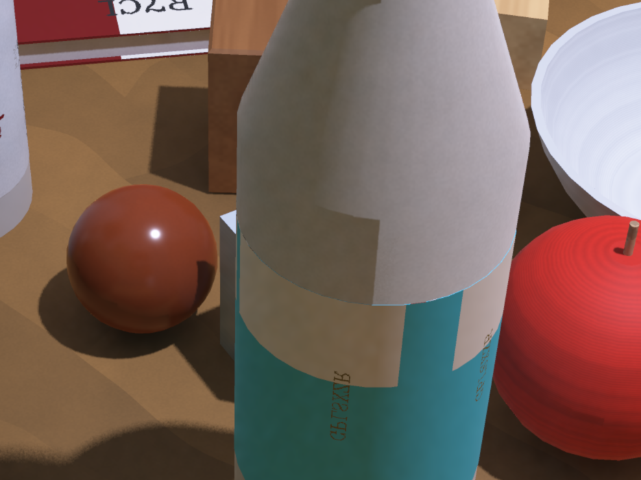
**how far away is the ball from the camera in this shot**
43.8 centimeters

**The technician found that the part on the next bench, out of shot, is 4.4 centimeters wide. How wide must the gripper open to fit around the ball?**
4.2 centimeters

